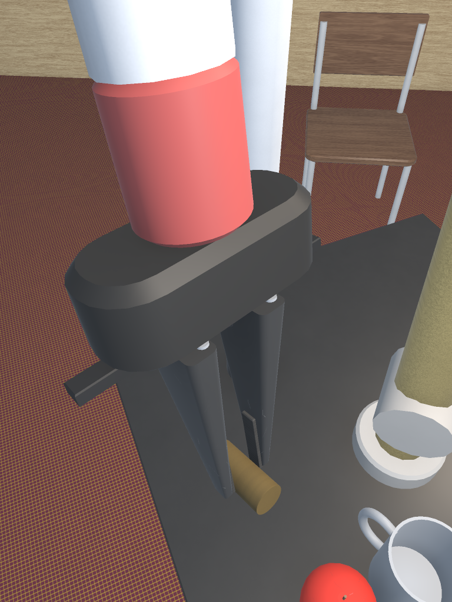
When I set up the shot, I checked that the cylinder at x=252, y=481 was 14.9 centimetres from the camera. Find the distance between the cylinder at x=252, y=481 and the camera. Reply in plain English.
14.9 centimetres.

